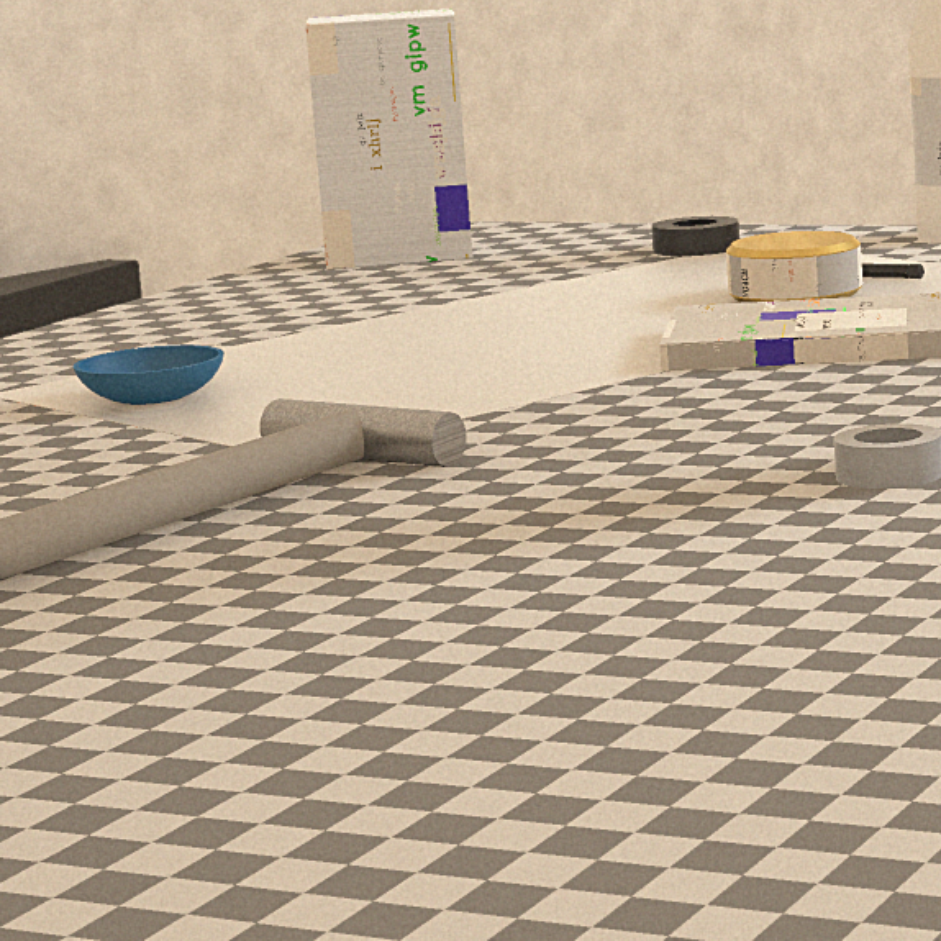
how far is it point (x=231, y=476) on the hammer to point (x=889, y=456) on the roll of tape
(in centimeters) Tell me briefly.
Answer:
Close to 31 cm.
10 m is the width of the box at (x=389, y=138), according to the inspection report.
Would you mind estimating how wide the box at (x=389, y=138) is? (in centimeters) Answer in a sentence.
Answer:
It looks closer to 10 cm, so I'd double-check that 10 m.
